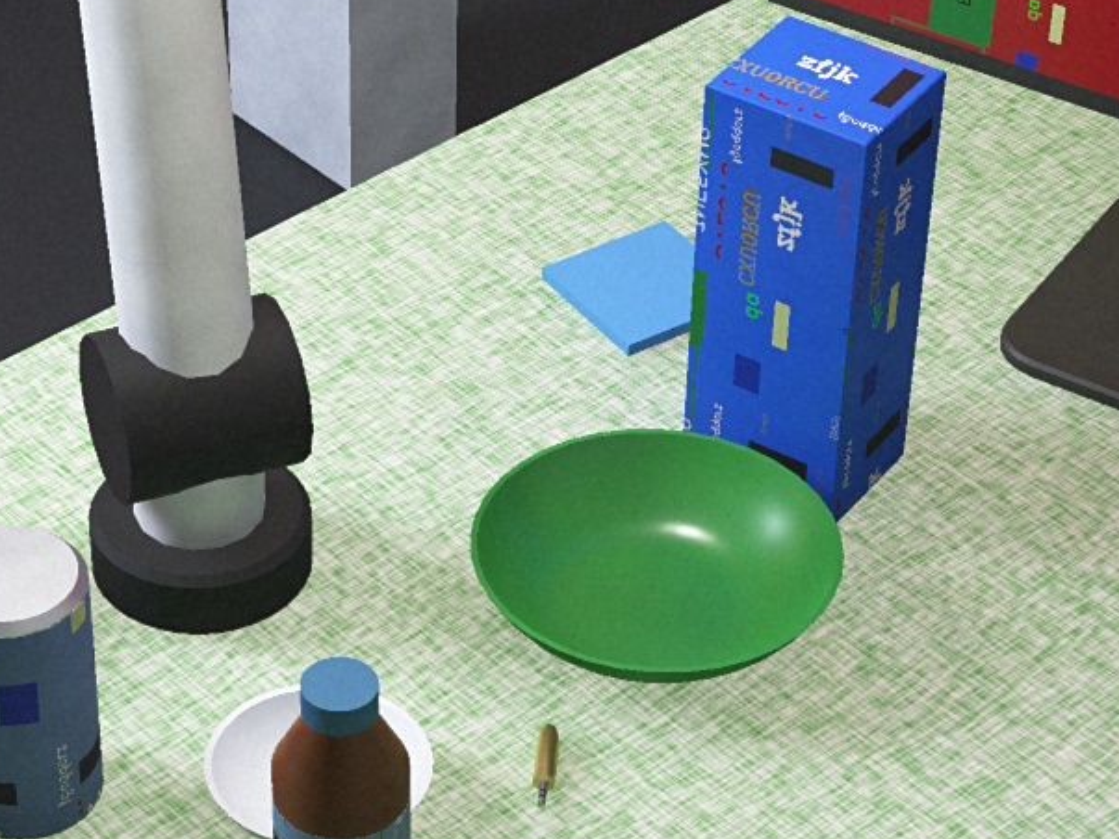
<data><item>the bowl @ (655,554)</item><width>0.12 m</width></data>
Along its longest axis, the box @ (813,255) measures 0.15 m.
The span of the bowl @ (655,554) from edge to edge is 0.12 m.
